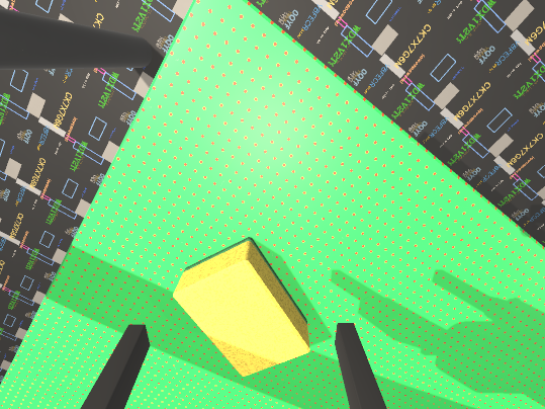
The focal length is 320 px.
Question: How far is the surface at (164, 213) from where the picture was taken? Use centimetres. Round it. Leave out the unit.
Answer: 26

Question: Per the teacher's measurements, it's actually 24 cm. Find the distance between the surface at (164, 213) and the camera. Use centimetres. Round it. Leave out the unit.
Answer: 24

